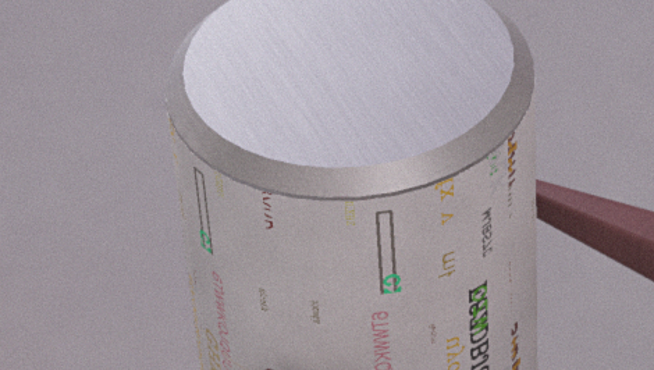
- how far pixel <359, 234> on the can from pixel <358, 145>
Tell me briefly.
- Roughly 1.7cm in a straight line.
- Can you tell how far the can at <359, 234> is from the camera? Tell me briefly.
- 50.3cm from the camera.
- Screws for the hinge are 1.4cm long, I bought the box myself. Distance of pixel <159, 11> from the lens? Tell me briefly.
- The depth is 278.5cm.
